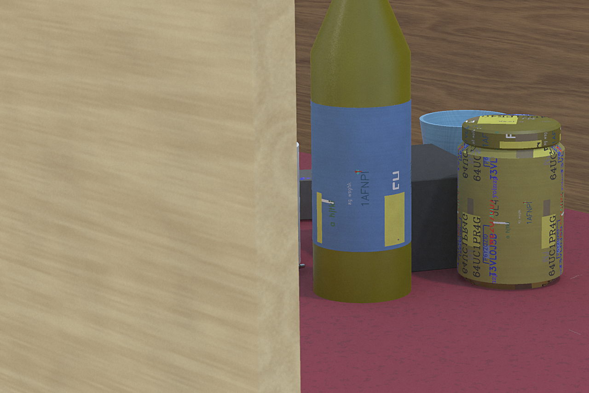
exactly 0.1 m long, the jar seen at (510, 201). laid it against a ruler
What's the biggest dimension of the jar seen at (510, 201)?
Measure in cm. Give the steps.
Real span ≈ 10.0 cm (from the question)
So the length is 10.0 cm.
